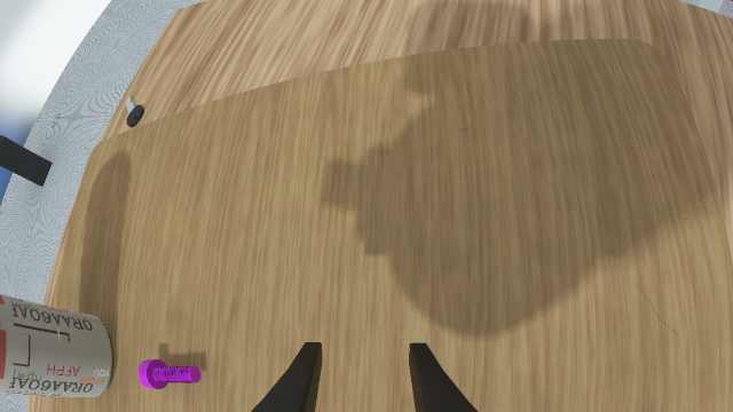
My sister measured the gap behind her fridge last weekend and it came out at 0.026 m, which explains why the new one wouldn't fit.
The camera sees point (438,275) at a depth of 0.127 m.
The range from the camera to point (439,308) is 0.123 m.
